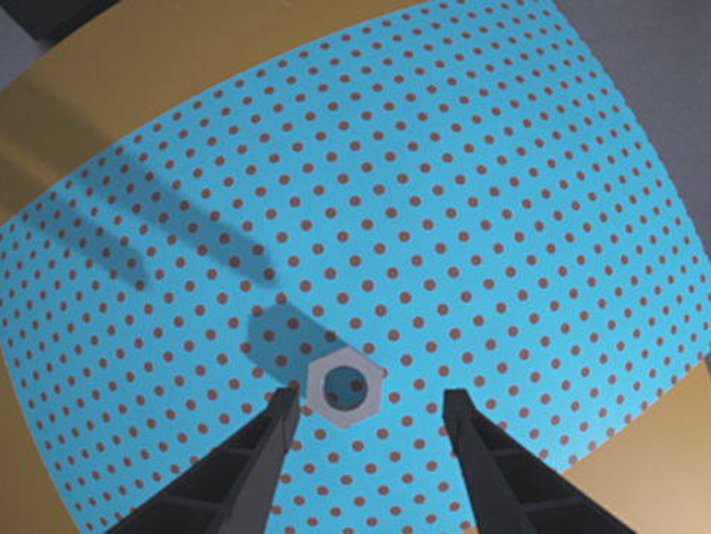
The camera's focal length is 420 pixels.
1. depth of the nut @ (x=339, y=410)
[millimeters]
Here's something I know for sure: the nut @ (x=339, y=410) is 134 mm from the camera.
134
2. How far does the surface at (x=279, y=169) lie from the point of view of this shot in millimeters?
157
